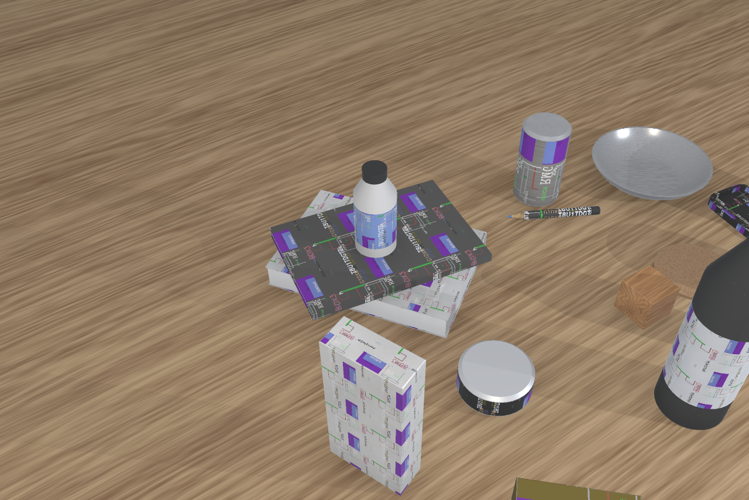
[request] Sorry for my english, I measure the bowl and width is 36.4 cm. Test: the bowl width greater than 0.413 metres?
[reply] No.
